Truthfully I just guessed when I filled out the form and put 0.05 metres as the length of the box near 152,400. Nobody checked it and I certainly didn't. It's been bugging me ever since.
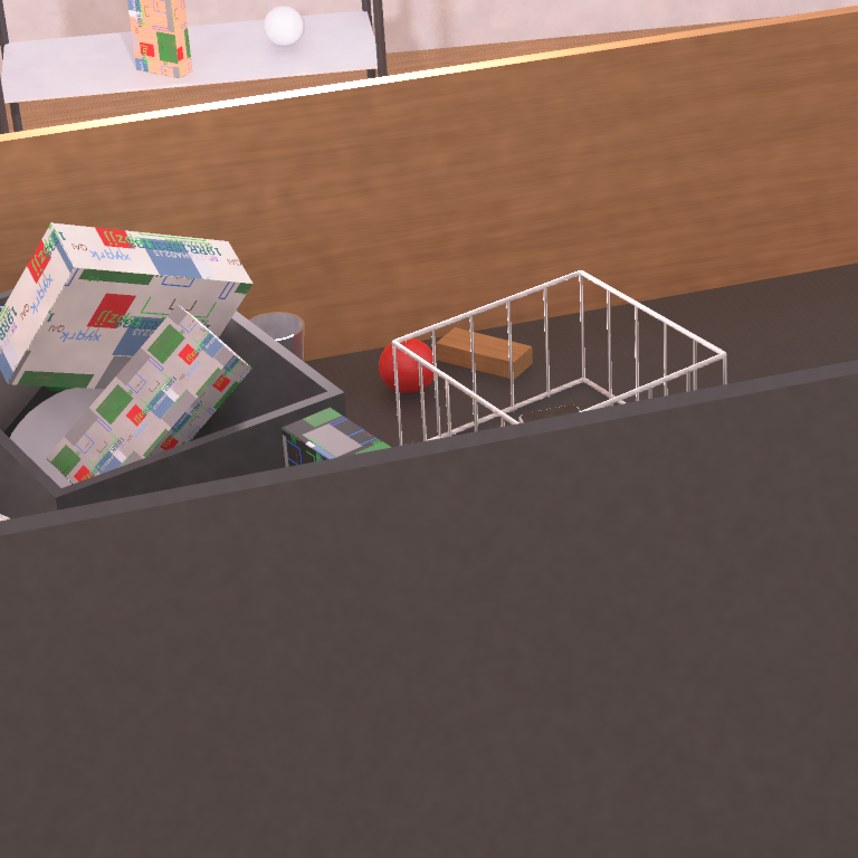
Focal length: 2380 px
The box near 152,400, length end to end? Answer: 0.17 metres
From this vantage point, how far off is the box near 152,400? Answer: 2.2 metres
